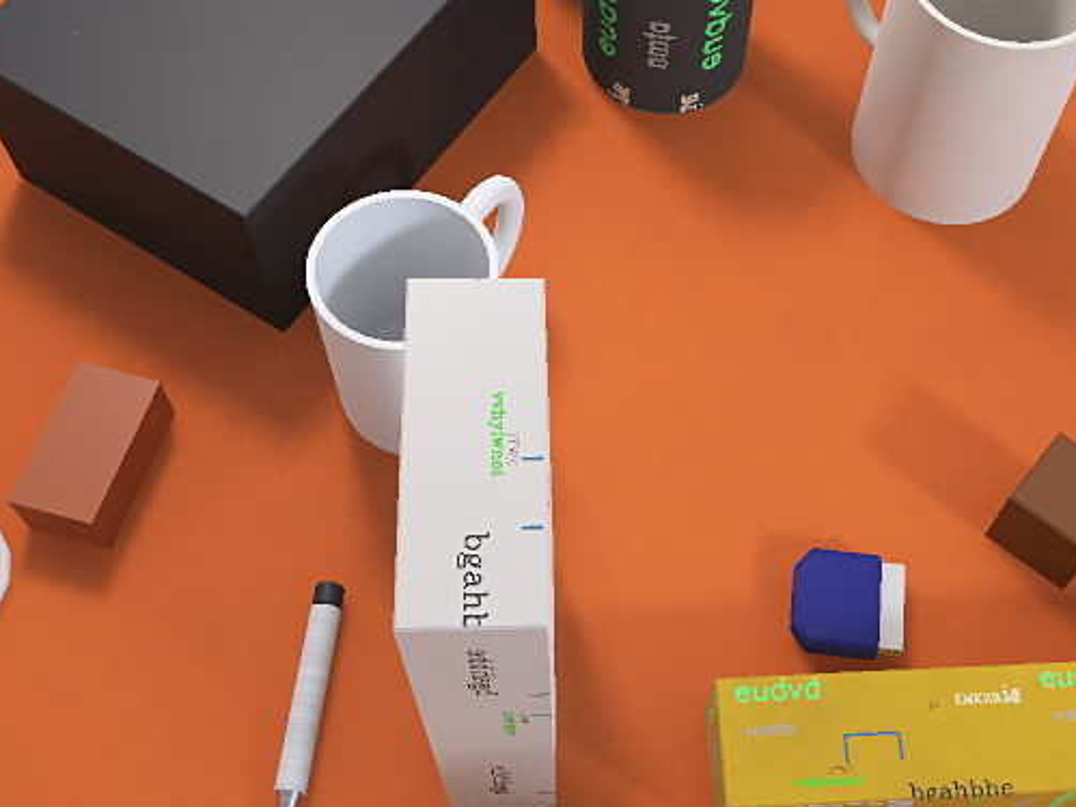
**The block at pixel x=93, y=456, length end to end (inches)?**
2.5

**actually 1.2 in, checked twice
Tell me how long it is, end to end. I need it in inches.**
1.2

